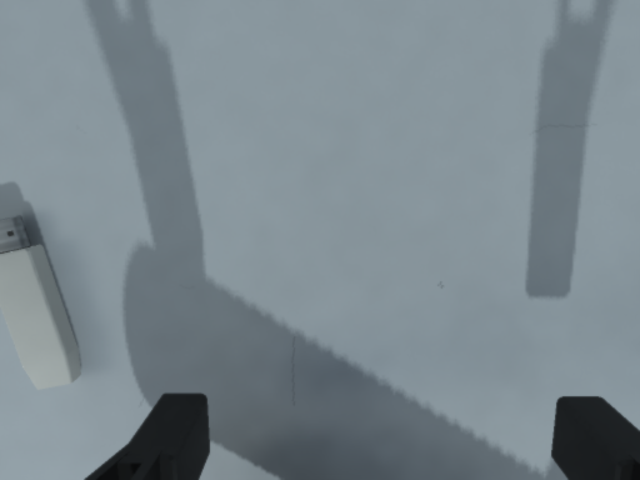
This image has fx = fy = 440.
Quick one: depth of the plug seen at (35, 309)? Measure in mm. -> ~95 millimeters
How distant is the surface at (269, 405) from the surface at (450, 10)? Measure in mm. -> ~93 millimeters
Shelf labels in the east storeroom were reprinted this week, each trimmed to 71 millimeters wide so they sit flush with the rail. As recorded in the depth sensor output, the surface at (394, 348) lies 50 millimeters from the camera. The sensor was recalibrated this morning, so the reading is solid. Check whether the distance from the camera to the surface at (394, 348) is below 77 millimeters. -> yes
